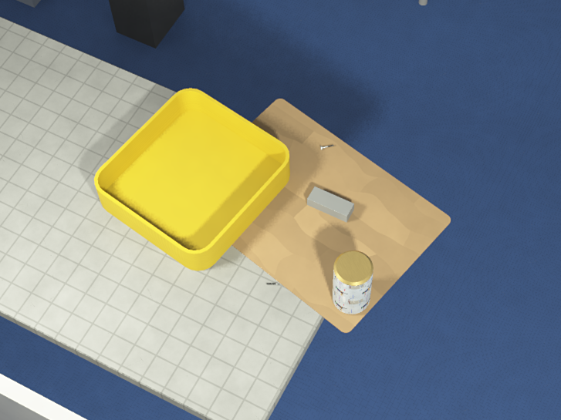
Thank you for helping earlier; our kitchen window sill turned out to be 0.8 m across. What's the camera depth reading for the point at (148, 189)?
Roughly 1.98 m.
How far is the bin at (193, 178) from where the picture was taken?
About 1.99 m.
